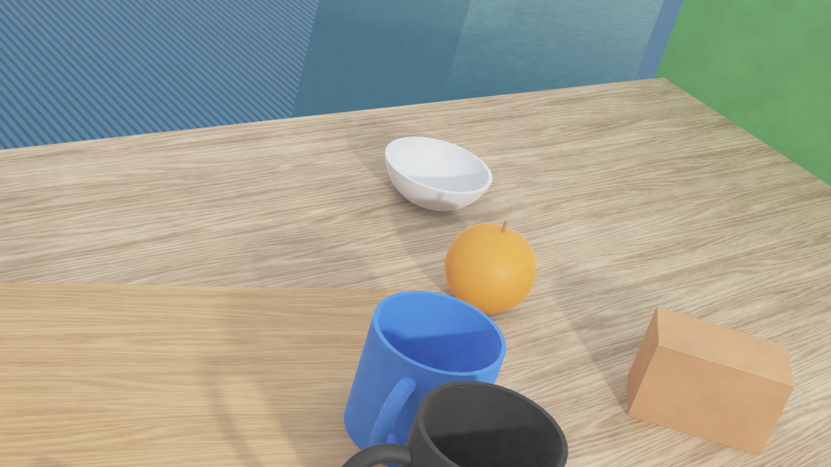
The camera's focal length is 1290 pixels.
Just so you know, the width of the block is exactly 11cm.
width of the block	11cm
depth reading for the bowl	114.6cm
